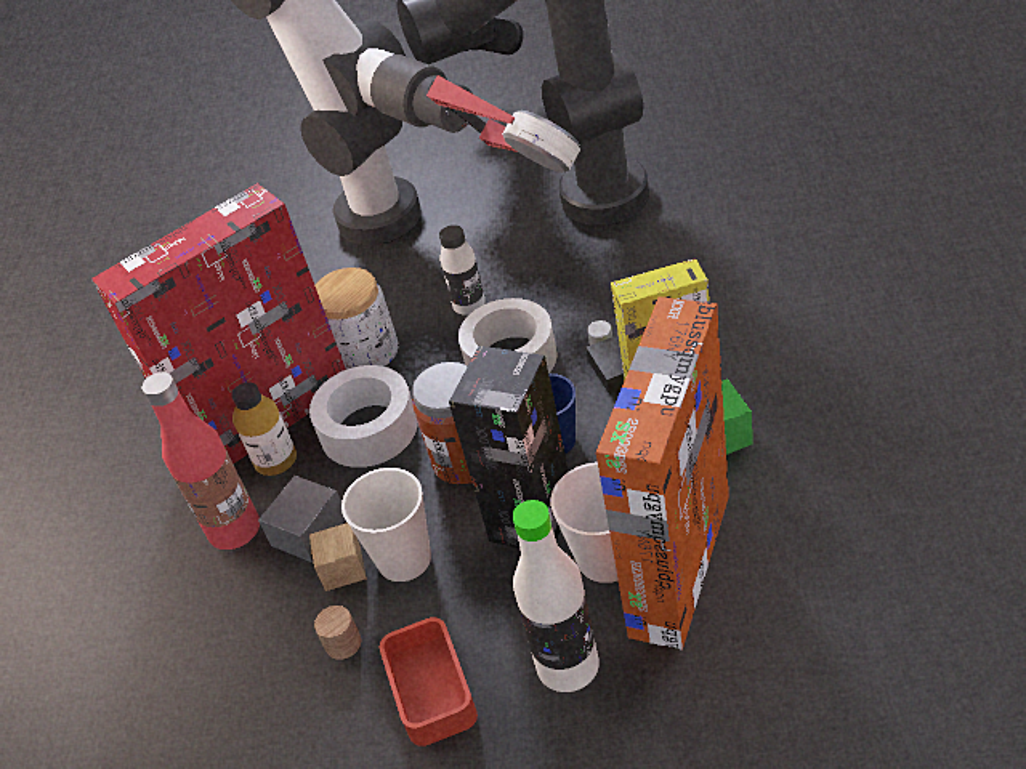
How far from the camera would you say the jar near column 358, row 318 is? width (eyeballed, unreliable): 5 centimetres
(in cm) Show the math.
Actual span ≈ 6.9 cm
Endpoints: (332, 328), (386, 308)
Span in the image = √((386 − 332)² + (328 − 308)²) = 58 px
Focal length ≈ 1230 px
Distance from the camera = focal length × actual span / span in the image = 1230 × 6.9 / 58 = 146.3 cm
